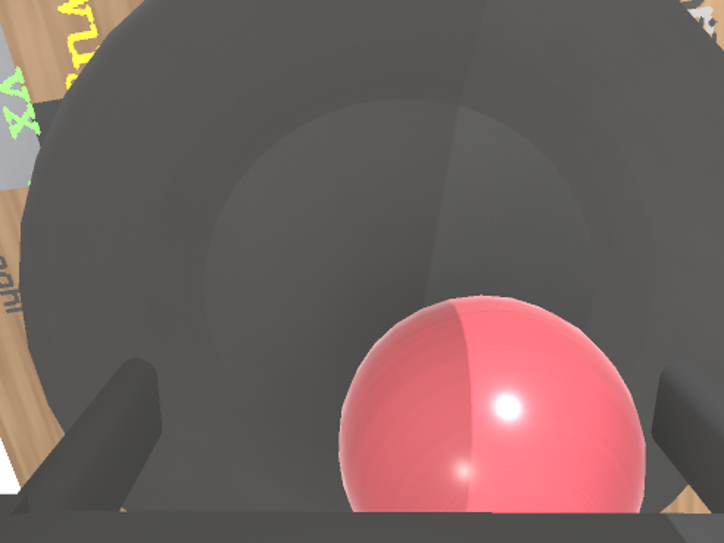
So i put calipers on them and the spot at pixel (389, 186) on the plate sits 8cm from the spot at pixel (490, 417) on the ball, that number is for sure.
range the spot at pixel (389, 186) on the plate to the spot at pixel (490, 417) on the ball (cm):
8
